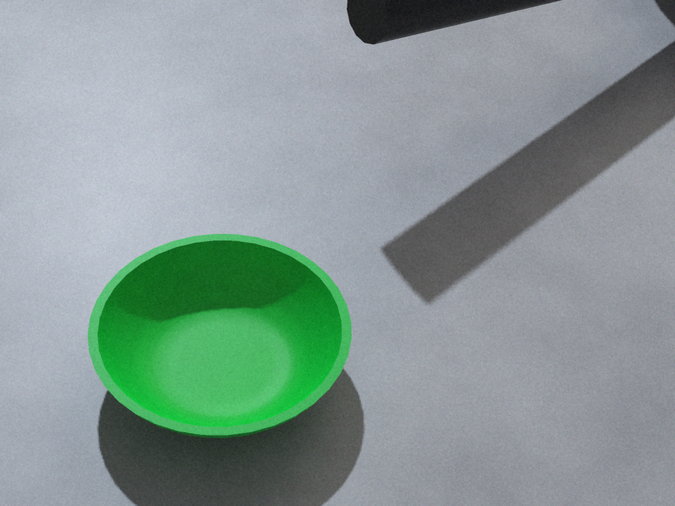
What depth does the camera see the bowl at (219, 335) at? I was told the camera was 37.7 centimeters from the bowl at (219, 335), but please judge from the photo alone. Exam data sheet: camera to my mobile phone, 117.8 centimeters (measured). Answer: Around 44 centimeters
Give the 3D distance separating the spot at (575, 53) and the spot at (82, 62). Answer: Around 19.9 centimeters
